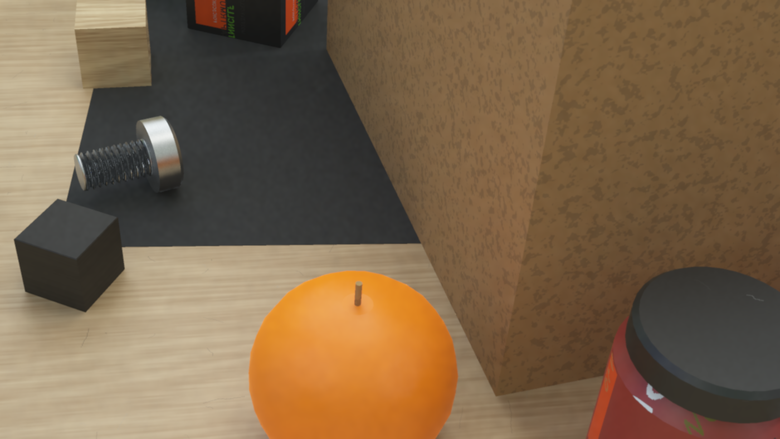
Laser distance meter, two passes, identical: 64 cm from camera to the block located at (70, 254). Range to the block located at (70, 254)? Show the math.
Depth ~ 64.0 cm (from the question)
There's nothing to calculate: the depth is 64.0 cm.
